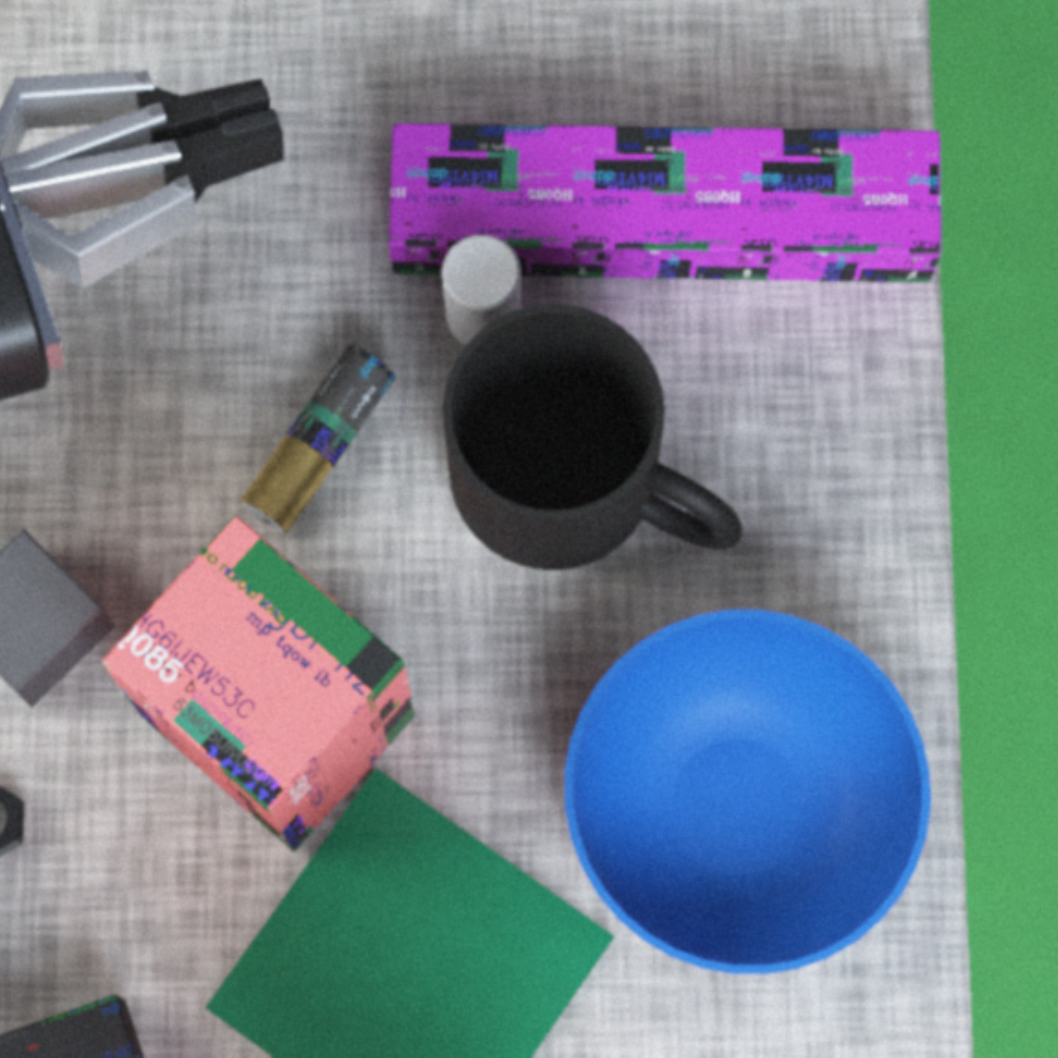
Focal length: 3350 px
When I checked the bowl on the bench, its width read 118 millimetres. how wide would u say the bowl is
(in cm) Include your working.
Real size = 11.8 cm, as given
Answer: 11.8 cm
